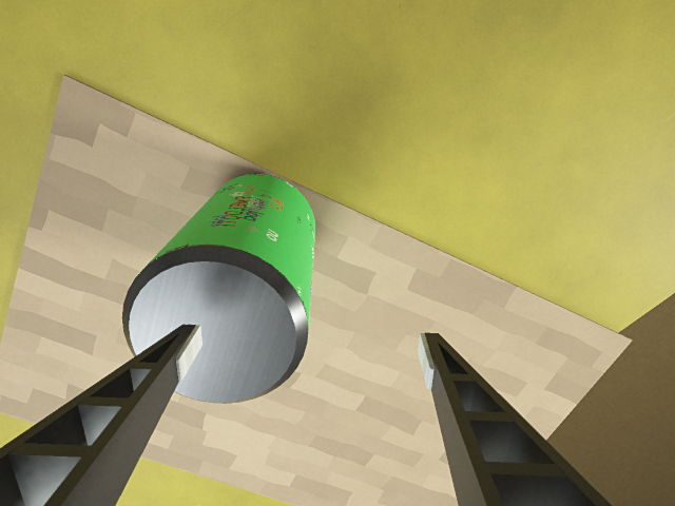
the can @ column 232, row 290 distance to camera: 14.5 cm
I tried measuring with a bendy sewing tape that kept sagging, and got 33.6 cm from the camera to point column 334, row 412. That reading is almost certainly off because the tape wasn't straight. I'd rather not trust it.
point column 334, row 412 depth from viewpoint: 32.1 cm
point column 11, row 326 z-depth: 28.7 cm
